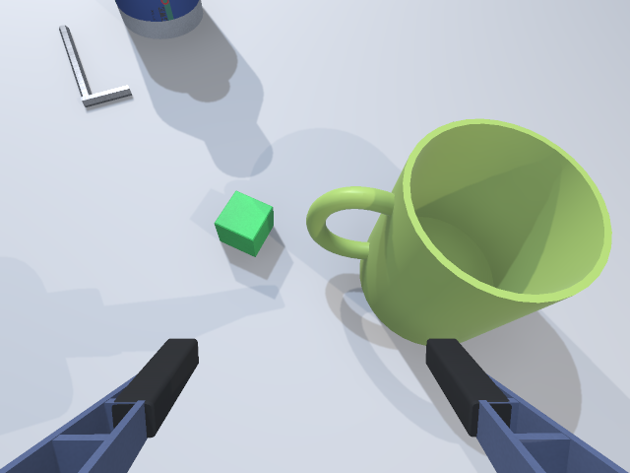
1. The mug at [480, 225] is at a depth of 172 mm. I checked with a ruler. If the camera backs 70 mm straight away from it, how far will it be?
242 mm
